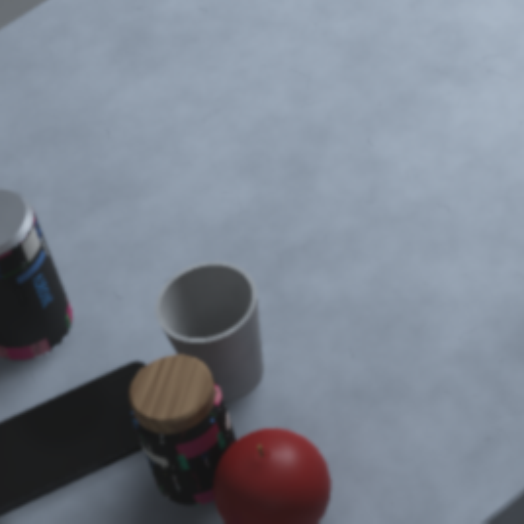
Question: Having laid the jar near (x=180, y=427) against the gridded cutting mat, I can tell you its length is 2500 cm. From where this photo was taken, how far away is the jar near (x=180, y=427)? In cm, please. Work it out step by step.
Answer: 2500 cm can't be right, so I'll go by the picture.
Physical span ≈ 10.6 cm
Edges: (160, 358), (208, 501)
Span in the image = √((208 - 160)² + (501 - 358)²) = 151 px
Focal length ≈ 2370 px
Depth = focal length · physical span / span in the image = 2370 · 10.6 / 151 = 166.4 cm
